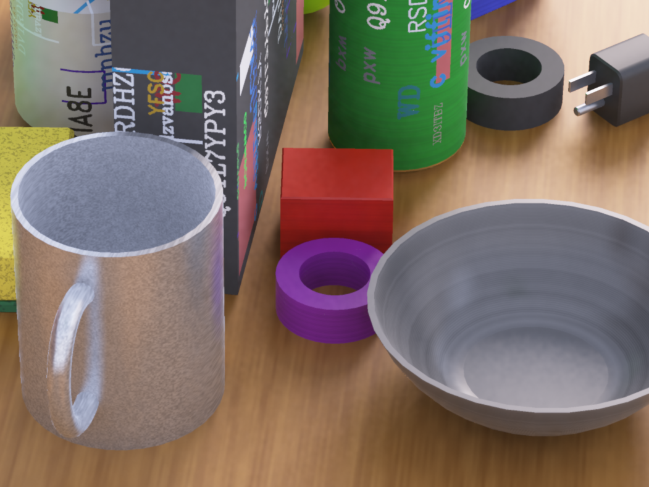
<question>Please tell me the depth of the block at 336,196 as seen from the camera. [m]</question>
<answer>~1.51 m</answer>
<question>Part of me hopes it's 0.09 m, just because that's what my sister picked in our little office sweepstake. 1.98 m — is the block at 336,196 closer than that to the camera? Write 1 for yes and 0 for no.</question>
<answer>1</answer>
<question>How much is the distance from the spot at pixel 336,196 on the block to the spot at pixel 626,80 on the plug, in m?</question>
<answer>~0.17 m</answer>
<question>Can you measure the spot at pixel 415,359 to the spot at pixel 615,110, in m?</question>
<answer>~0.22 m</answer>
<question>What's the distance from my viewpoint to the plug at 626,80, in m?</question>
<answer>~1.6 m</answer>
